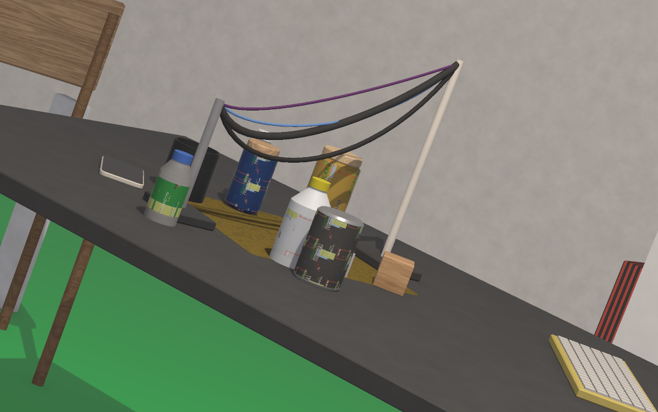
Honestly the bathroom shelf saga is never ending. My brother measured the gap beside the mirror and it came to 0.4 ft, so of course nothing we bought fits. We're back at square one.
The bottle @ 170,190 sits 9.4 ft from the camera.
